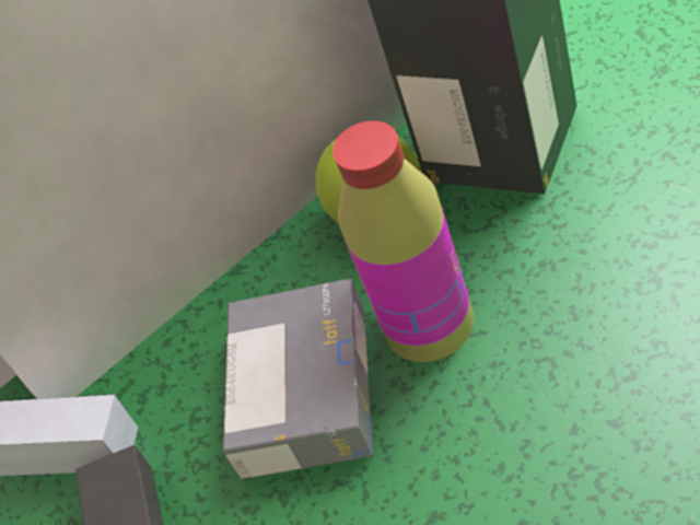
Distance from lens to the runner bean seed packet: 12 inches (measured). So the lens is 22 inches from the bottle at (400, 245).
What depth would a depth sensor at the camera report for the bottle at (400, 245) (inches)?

That's given as 22 inches.

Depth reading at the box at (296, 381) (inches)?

The depth is 23.9 inches.

